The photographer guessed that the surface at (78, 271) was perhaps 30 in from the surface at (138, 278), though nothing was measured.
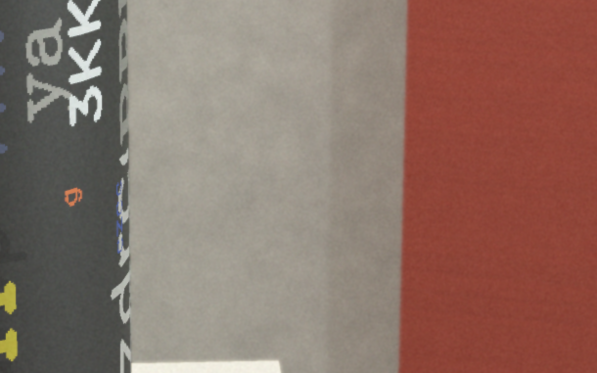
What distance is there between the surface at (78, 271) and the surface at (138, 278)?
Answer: Roughly 122 in.
